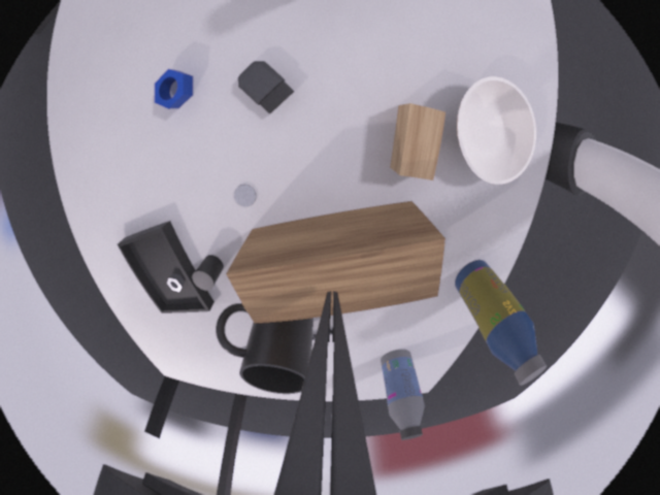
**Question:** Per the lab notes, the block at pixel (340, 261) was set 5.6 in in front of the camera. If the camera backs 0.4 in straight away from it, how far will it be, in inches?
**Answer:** 6 in

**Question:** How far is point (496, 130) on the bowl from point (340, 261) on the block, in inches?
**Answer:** 7.4 in

